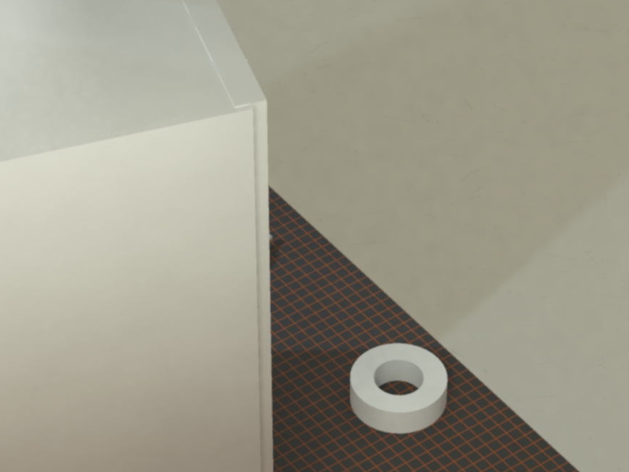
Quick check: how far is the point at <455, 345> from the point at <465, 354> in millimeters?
Approx. 19 mm.

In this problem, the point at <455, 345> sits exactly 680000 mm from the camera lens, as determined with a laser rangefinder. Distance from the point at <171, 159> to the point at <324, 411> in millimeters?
Approx. 457 mm.

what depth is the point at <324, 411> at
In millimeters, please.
Approx. 1597 mm.

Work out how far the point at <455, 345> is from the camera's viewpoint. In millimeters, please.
680000 mm can't be right. It looks like about 2989 mm.

